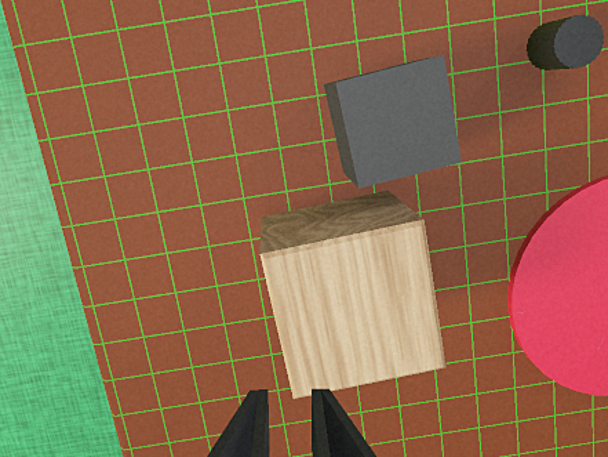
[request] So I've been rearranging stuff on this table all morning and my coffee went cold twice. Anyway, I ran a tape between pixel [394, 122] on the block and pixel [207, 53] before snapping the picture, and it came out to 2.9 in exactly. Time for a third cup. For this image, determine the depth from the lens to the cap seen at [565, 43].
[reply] 7 in.
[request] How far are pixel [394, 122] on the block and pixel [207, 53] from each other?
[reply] 2.9 in.
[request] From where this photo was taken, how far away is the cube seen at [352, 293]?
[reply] 6.3 in.
